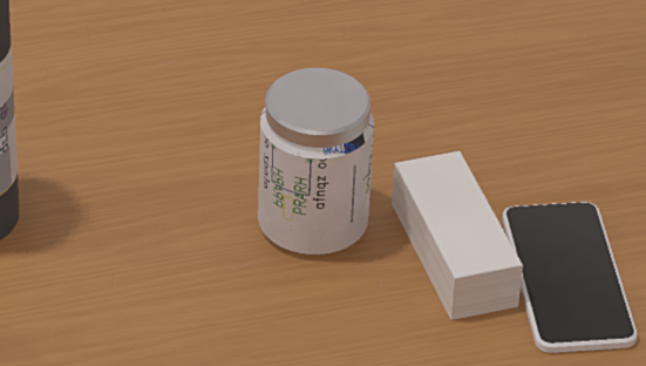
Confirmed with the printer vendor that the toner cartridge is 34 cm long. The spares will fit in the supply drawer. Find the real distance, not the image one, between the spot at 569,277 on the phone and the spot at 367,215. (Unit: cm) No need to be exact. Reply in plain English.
The spot at 569,277 on the phone and the spot at 367,215 are 15 cm apart.

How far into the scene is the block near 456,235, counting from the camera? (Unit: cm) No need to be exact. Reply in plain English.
The range from the camera to the block near 456,235 is 186 cm.

